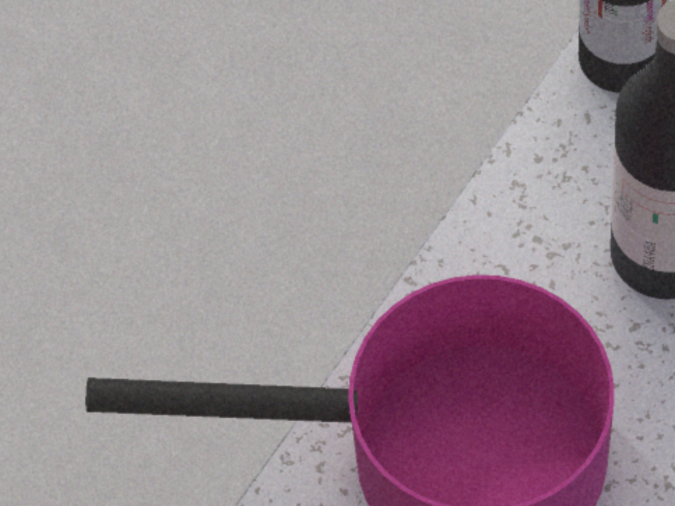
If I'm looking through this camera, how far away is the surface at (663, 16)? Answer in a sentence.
The camera depth at the surface at (663, 16) is 9.6 feet.
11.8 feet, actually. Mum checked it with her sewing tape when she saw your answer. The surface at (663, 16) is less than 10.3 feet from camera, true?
no
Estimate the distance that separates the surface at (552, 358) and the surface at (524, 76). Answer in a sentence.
The distance from the surface at (552, 358) to the surface at (524, 76) is 4.8 feet.
